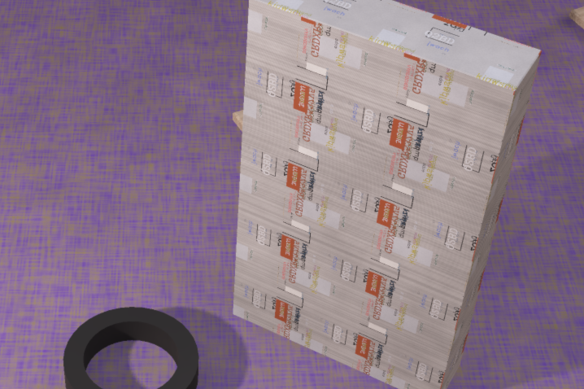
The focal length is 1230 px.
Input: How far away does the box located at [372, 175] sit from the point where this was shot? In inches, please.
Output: 33.9 inches
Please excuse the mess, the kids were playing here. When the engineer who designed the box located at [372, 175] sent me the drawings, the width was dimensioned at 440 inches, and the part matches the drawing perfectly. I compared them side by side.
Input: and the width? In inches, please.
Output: 440 inches can't be right. It looks like about 7.6 inches.
